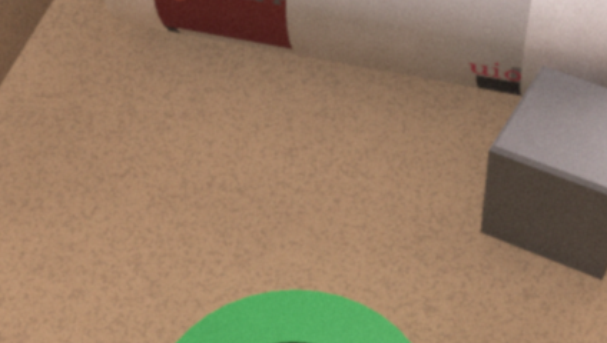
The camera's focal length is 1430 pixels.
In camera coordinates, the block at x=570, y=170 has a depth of 33 cm.
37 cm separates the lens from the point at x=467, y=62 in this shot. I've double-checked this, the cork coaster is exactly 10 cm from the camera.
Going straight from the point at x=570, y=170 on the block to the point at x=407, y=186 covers 6 cm.
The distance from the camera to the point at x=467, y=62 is 37 cm.
